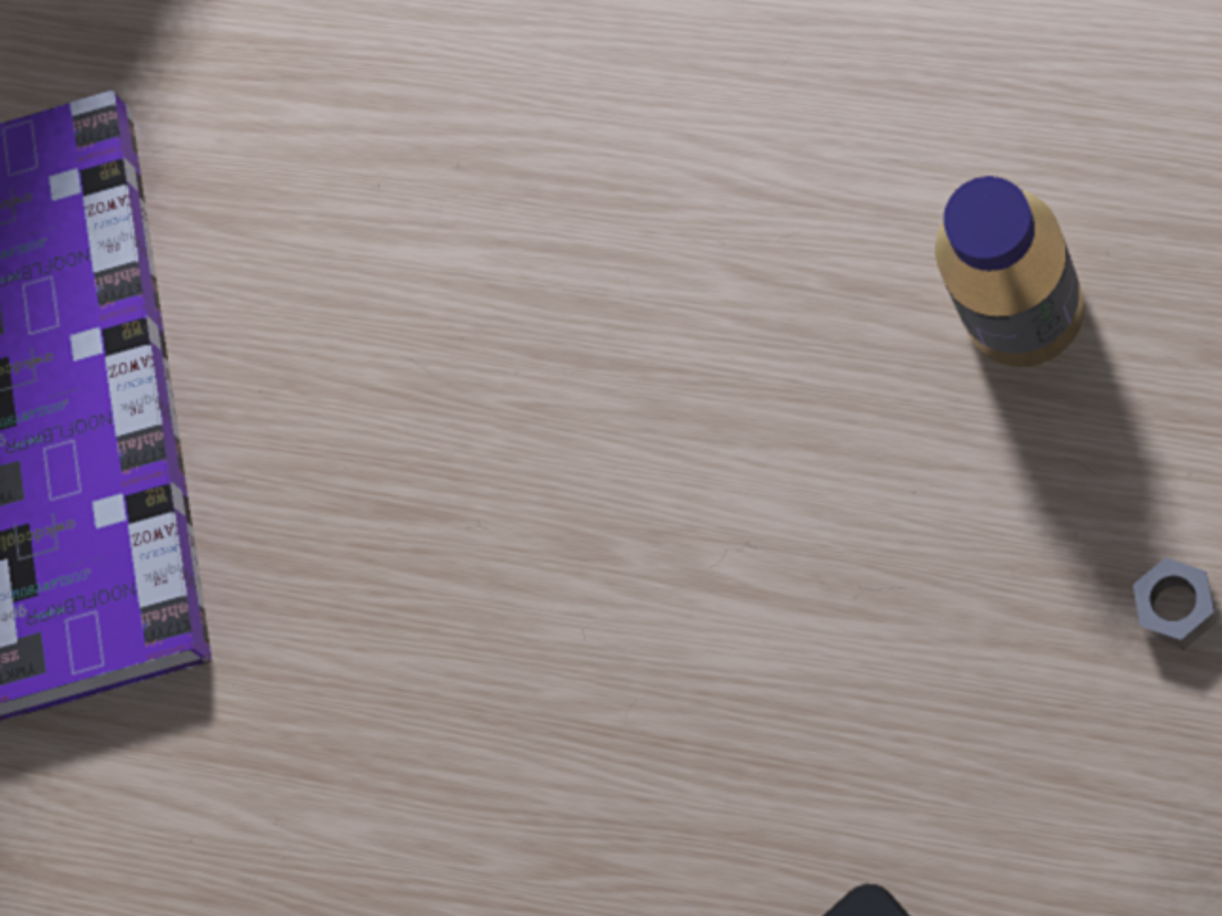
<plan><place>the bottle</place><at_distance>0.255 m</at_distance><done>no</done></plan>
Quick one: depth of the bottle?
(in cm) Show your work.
Actual size: about 4.3 cm
Opposite edges: (951, 294), (1066, 245)
Size in the image = sqrt((1066 - 951)^2 + (294 - 245)^2) = 125 px
Focal length: about 3420 px
Depth = focal length * actual size / size in the image = 3420 * 4.3 / 125 = 117.6 cm
